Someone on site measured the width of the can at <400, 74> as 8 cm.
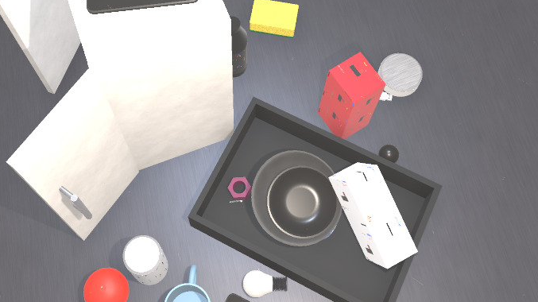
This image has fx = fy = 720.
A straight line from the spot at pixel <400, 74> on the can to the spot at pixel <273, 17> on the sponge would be 27 cm long.
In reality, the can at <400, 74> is 8 cm wide.
